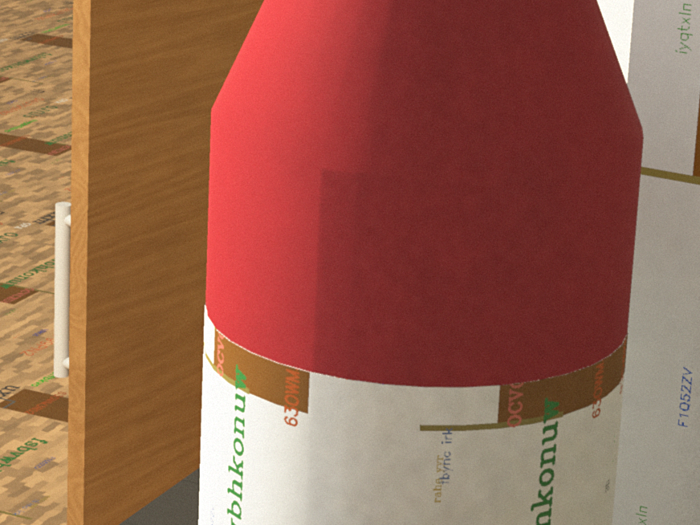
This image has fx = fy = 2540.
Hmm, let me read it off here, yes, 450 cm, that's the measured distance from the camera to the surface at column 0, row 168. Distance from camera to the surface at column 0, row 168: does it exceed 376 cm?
Yes

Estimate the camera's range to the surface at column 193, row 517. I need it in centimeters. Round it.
Roughly 102 cm

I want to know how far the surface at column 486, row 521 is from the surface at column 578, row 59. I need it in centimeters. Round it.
Roughly 11 cm

